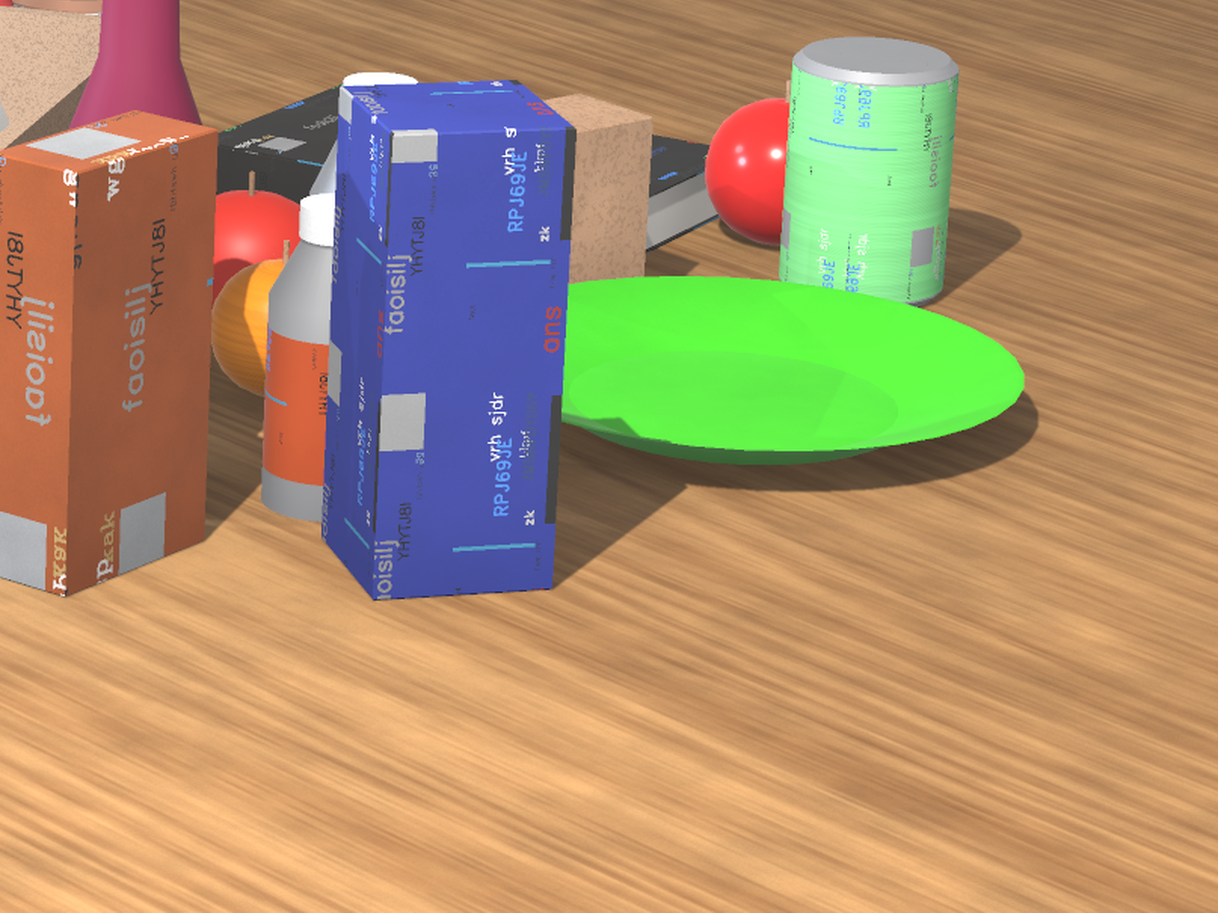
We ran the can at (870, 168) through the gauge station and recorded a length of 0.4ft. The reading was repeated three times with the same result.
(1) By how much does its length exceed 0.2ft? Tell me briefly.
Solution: It works out to 0.2ft.
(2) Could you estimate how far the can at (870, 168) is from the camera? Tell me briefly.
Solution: The can at (870, 168) is at a depth of 8.3ft.
